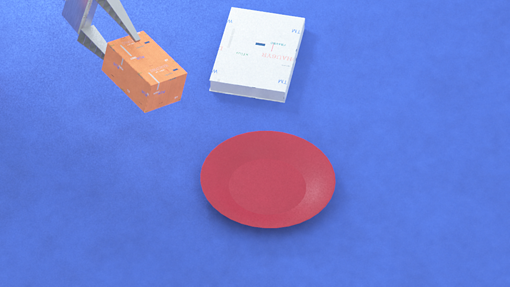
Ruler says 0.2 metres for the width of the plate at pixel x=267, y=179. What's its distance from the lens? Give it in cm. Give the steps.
Actual size: about 20.0 cm, as given
Opposite edges: (200, 179), (334, 179)
Apparent size = 334 - 200 = 134 px
Focal length: about 2250 px
Depth = focal length * actual size / apparent size = 2250 * 20.0 / 134 = 335.8 cm
